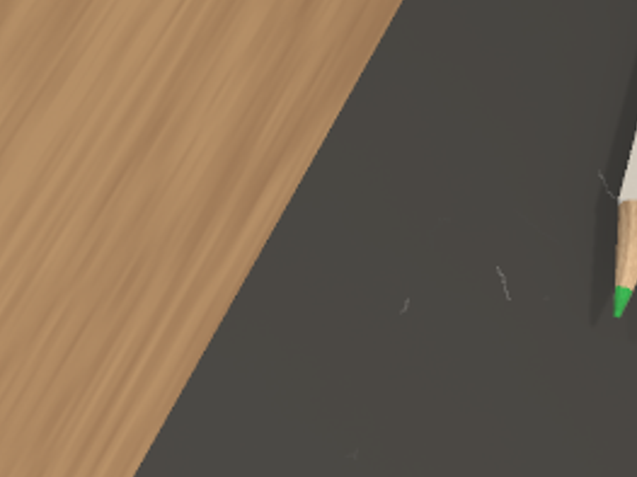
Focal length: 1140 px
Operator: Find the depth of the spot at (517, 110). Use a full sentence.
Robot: The camera is separated from the spot at (517, 110) by 210 millimeters.
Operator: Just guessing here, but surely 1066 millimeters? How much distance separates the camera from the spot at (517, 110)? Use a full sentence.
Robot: Seen from the camera, the spot at (517, 110) lies at a depth of 210 millimeters.
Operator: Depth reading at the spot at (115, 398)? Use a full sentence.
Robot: Along the camera's viewing axis, the spot at (115, 398) is 181 millimeters out.
